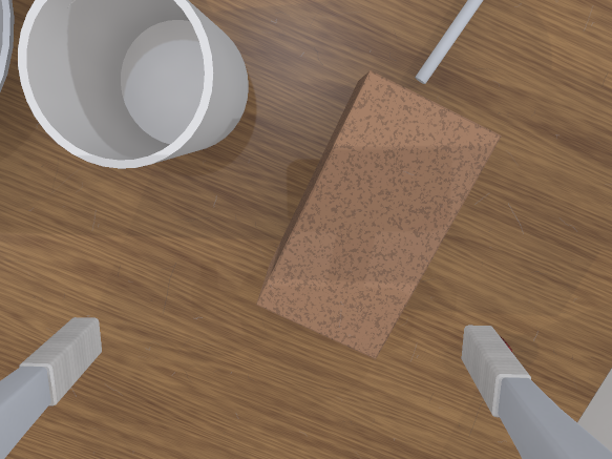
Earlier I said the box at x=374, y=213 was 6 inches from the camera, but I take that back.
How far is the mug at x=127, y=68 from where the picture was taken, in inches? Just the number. 10
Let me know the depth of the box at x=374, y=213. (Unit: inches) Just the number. 8
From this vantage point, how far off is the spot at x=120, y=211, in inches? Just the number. 10
